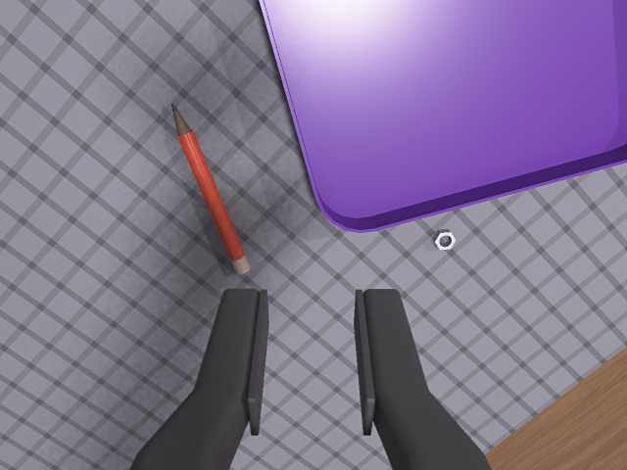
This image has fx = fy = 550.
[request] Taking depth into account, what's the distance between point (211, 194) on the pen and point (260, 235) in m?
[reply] 0.046 m
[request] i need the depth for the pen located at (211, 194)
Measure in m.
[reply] 0.356 m
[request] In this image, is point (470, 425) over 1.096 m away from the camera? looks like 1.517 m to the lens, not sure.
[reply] nope
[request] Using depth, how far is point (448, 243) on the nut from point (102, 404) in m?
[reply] 0.29 m
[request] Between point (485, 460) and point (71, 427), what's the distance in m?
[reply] 0.42 m
